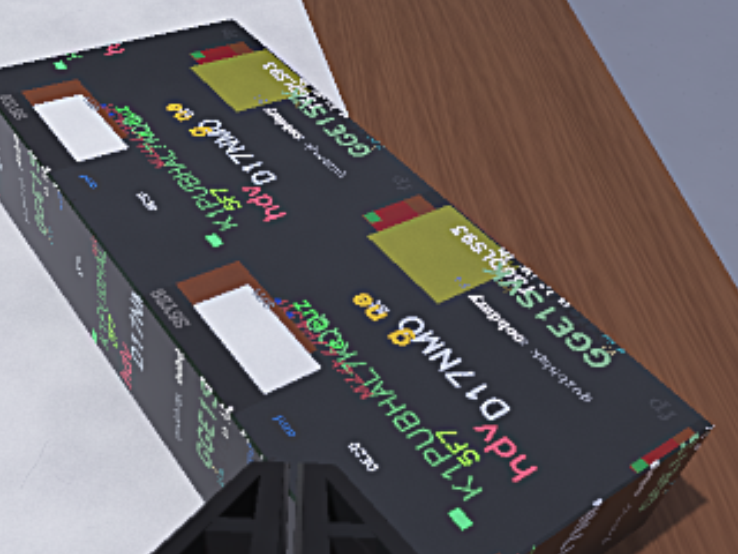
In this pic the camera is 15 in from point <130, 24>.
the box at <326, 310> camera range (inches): 8.3
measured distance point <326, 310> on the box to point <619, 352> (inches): 2.8
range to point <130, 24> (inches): 15
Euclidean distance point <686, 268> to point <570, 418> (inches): 5.6
